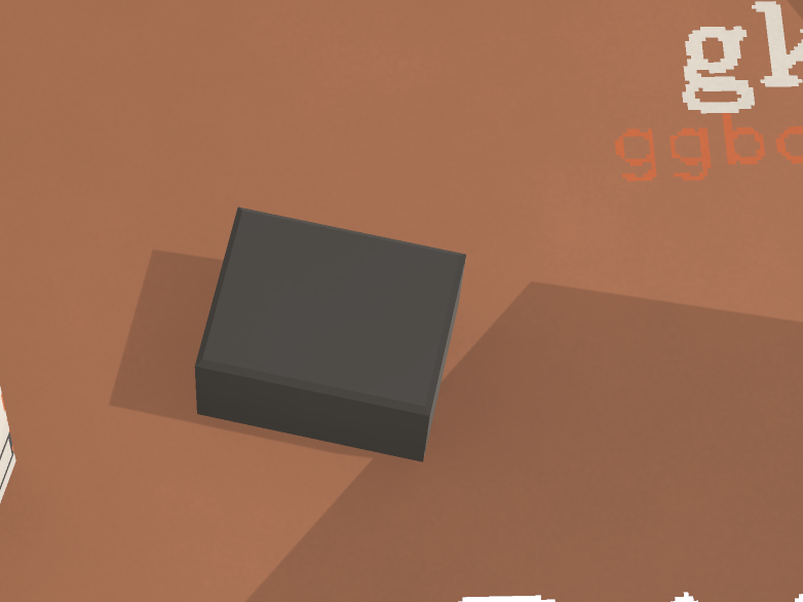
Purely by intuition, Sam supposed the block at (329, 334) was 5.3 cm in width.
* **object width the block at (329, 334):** 3.5 cm.
